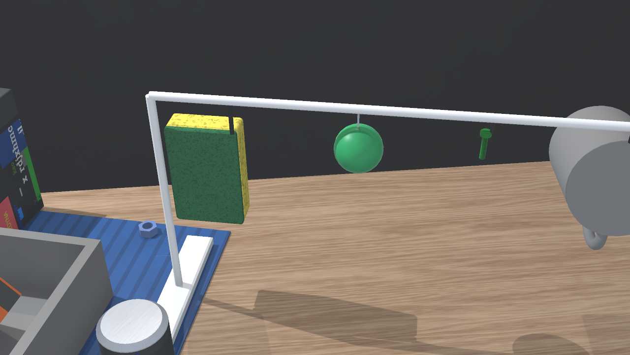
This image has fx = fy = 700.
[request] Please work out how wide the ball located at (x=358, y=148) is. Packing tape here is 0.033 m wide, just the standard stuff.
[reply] 0.042 m
